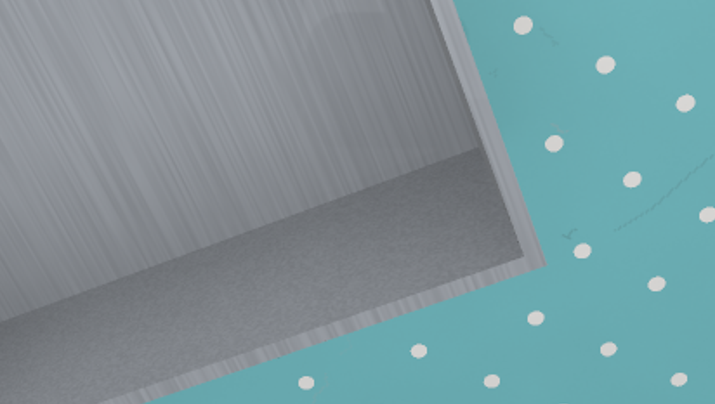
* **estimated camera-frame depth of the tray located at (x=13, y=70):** 20.3 centimetres
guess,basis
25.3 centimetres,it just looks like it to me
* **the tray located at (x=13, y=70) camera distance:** 20.3 centimetres
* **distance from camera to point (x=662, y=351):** 24.6 centimetres
